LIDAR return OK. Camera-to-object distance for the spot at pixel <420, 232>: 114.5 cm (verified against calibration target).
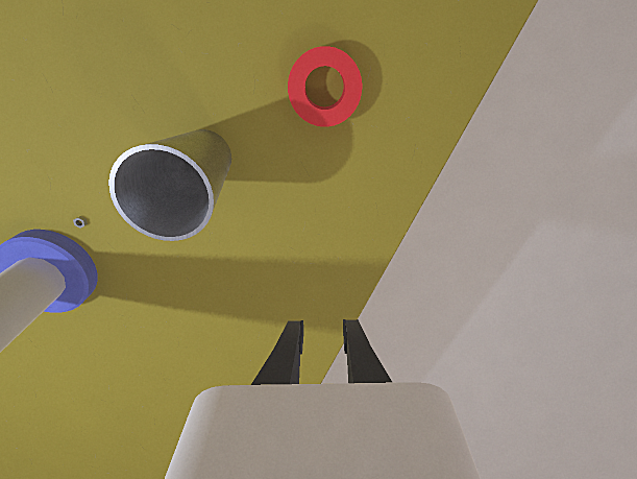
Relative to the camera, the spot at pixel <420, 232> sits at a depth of 114.5 cm.
